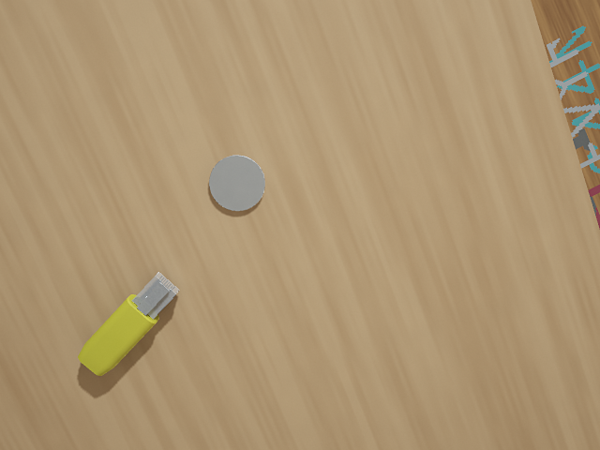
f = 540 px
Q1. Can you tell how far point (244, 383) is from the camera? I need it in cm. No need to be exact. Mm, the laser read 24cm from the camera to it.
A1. 24cm

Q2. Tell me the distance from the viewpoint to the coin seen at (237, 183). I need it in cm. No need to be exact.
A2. about 22cm

